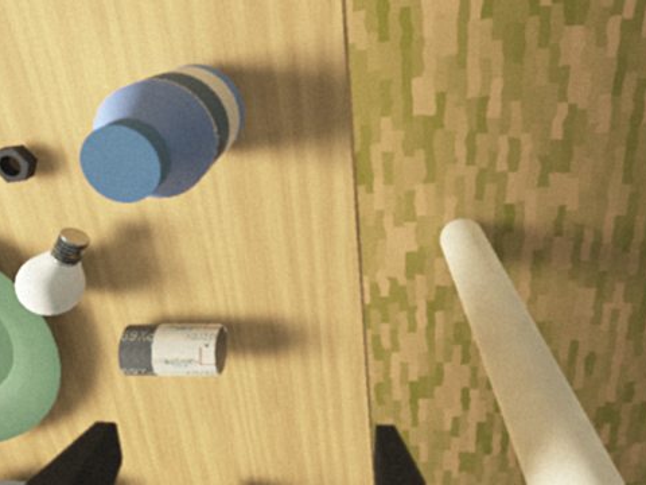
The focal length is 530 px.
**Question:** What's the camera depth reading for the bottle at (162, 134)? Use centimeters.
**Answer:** 21.1 centimetres

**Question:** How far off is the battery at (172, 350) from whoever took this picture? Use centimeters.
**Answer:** 33.6 centimetres

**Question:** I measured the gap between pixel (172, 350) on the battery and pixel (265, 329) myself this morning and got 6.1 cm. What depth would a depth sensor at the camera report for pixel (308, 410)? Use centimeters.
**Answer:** 38.7 centimetres

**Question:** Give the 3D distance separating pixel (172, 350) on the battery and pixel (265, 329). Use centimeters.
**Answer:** 6.1 centimetres

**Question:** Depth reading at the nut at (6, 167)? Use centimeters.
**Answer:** 31.8 centimetres

